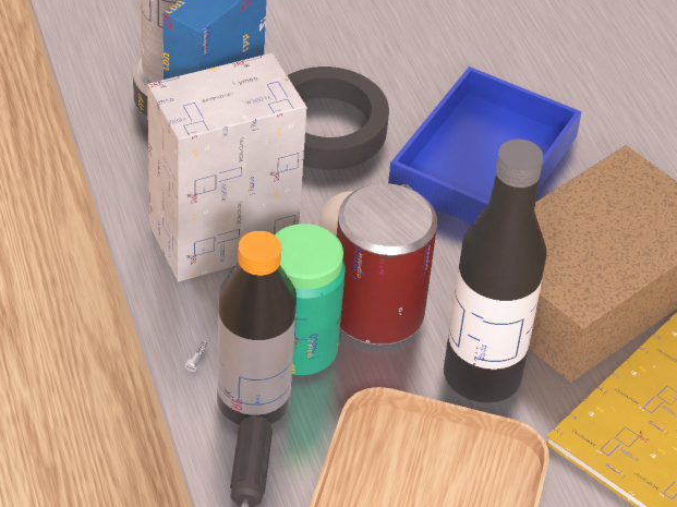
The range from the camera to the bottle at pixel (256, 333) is 1.32 m.
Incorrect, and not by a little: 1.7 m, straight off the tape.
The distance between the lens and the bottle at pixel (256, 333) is 1.7 m.
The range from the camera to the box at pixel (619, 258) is 1.84 m.
